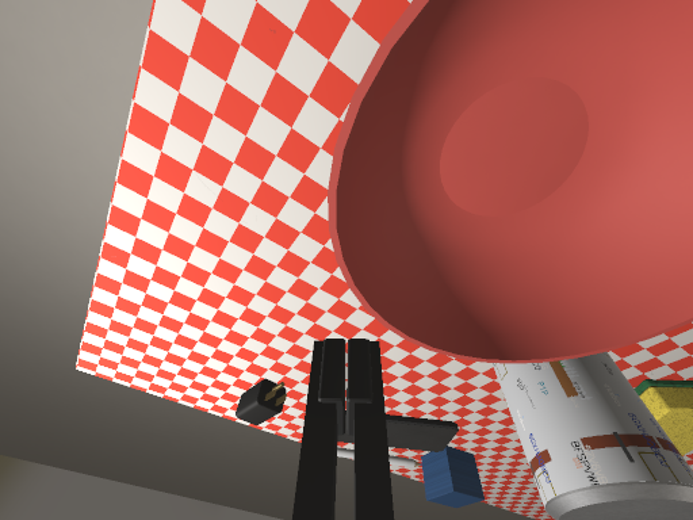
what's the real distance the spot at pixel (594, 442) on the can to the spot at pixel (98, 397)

The direct distance between the spot at pixel (594, 442) on the can and the spot at pixel (98, 397) works out to 108 inches.

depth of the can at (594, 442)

The z-distance from the camera to the can at (594, 442) is 5.5 inches.

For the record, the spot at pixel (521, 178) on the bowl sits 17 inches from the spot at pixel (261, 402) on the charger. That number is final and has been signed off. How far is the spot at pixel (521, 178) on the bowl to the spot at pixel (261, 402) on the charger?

The direct distance between the spot at pixel (521, 178) on the bowl and the spot at pixel (261, 402) on the charger works out to 17 inches.

